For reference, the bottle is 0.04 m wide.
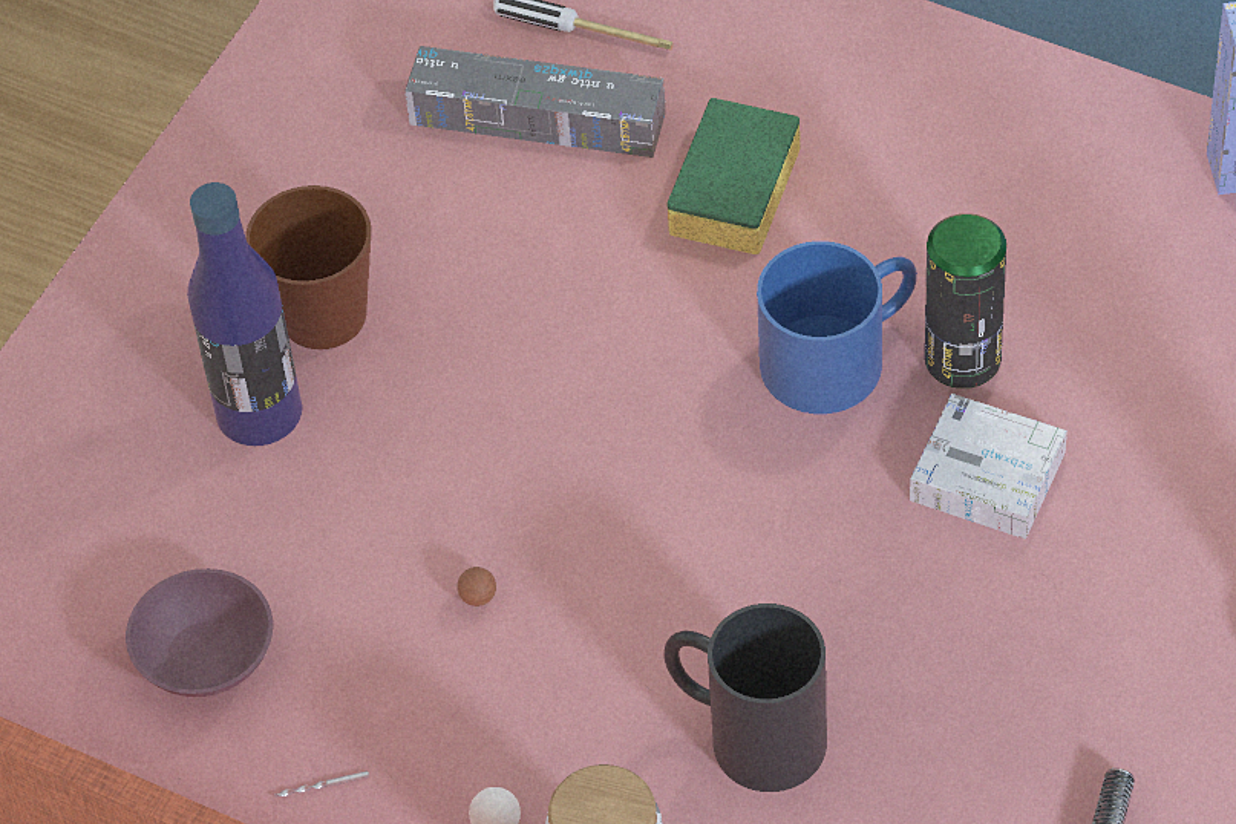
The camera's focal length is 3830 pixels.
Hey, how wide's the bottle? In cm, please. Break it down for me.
Physical size: about 4.0 cm (your figure)
No estimate is needed, so the answer is 4.0 cm.
